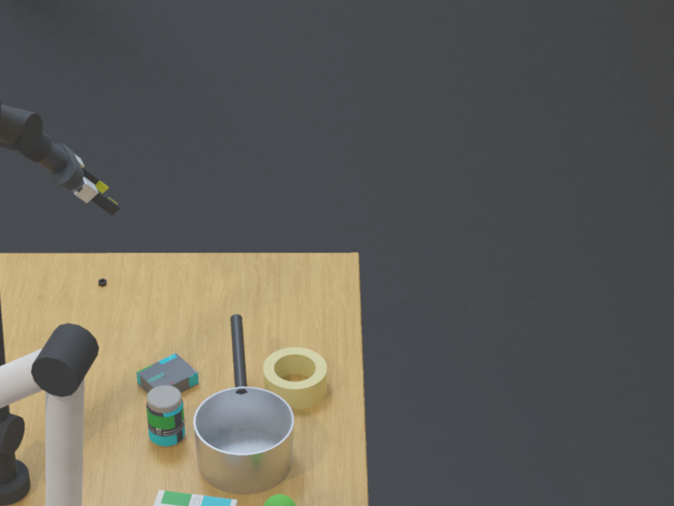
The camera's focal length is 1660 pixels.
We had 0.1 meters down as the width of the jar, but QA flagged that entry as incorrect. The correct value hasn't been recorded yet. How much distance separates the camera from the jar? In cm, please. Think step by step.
True span ≈ 6.2 cm
Edges: (147, 417), (183, 414)
Span in the image = √((183 − 147)² + (417 − 414)²) = 36 px
Distance = focal length × true span / span in the image = 1660 × 6.2 / 36 = 285.9 cm
